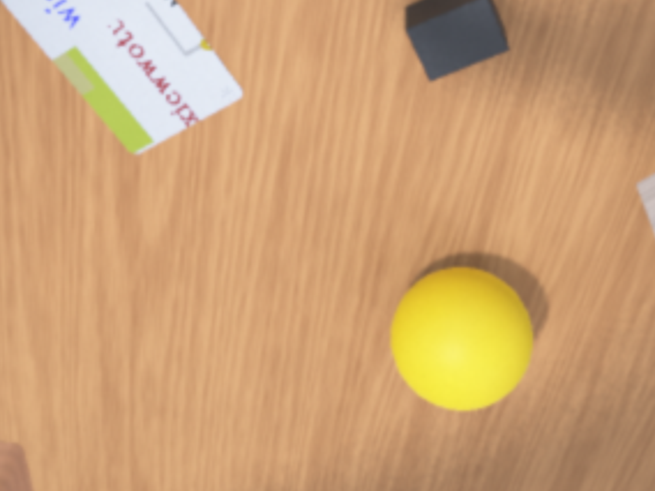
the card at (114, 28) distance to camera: 34.6cm
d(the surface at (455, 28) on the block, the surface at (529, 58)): 4.1cm
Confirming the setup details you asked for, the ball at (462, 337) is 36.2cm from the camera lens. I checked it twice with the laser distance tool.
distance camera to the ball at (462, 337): 36.2cm
